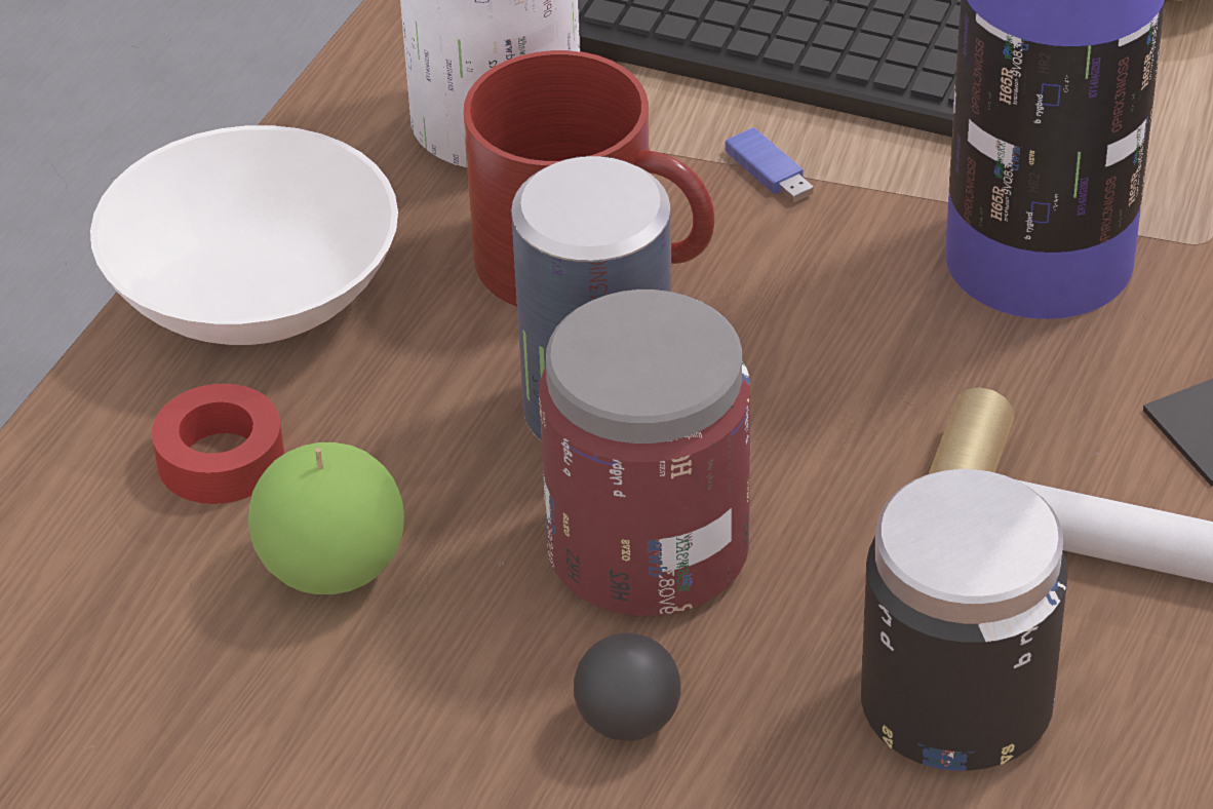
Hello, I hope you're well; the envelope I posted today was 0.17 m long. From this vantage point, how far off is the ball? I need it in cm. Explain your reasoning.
Physical size ≈ 4.2 cm
Edge pixels: (574, 686), (679, 686)
Apparent size = 679 - 574 = 105 px
Focal length ≈ 3230 px
Distance = focal length × physical size / apparent size = 3230 × 4.2 / 105 = 129.2 cm
